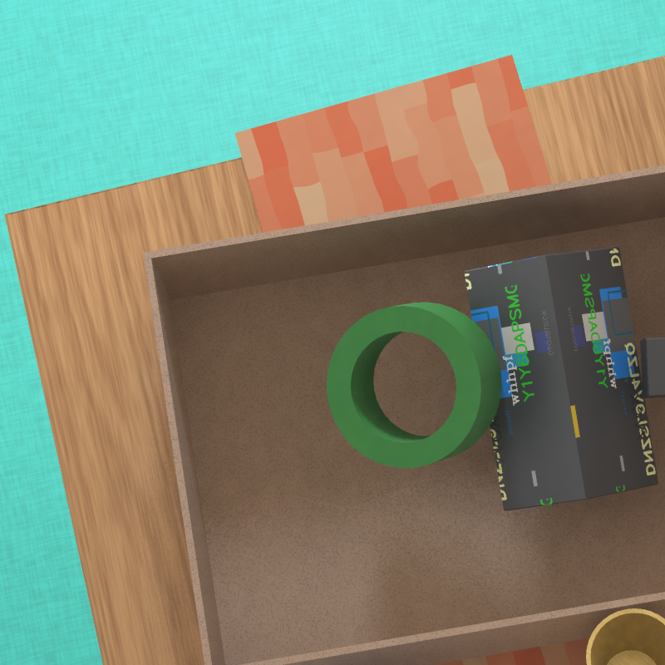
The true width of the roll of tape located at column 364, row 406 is 12 cm.
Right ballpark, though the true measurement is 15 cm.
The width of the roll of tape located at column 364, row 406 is 15 cm.
